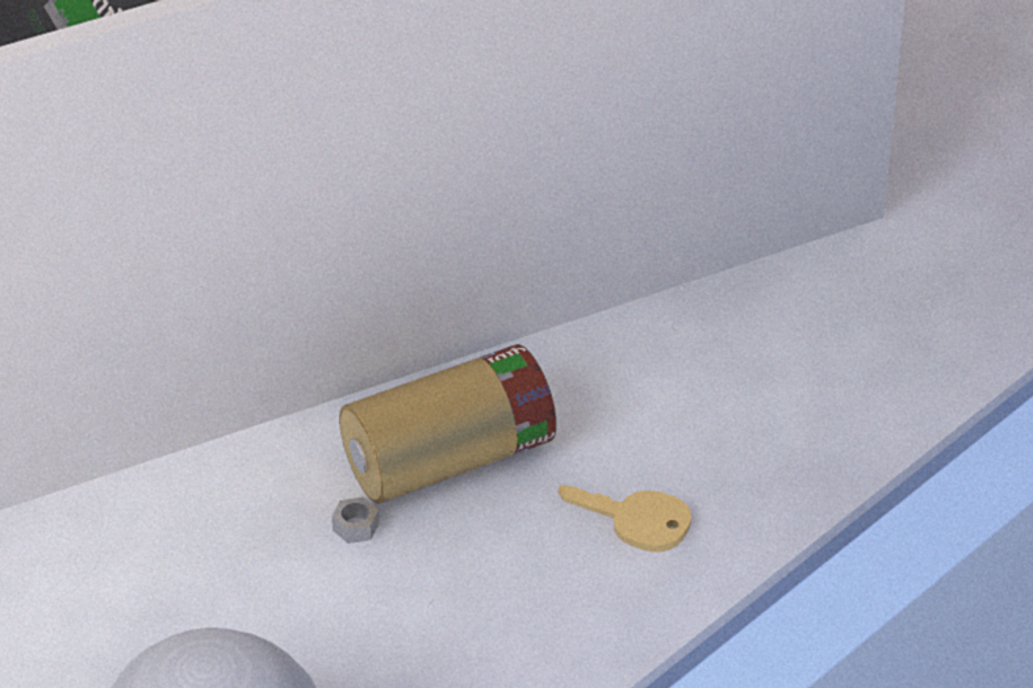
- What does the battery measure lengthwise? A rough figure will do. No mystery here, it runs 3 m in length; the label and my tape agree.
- Roughly 3 inches. The 3 m figure must have the wrong number or unit.
